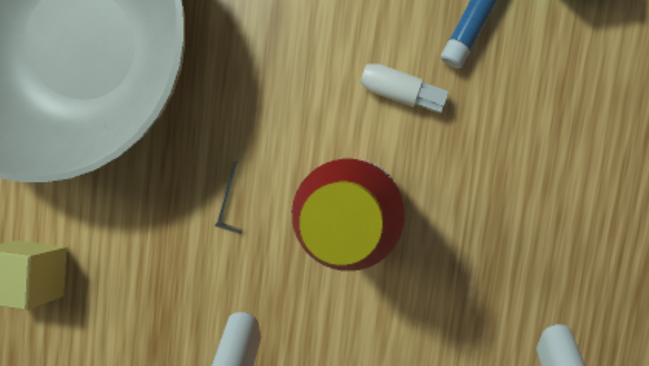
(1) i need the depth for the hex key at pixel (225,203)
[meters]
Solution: About 0.27 meters
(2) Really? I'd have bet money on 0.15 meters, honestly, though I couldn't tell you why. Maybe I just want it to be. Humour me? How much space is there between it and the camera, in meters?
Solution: About 0.27 meters
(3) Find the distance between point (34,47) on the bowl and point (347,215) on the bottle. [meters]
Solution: About 0.22 meters
